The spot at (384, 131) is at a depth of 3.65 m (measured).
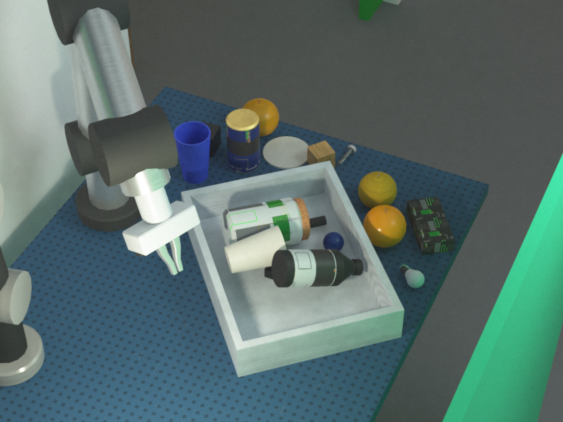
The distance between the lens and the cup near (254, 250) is 2.03 m.
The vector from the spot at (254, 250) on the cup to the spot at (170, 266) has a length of 0.23 m.
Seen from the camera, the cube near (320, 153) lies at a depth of 2.28 m.
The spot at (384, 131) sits 3.65 m from the camera.
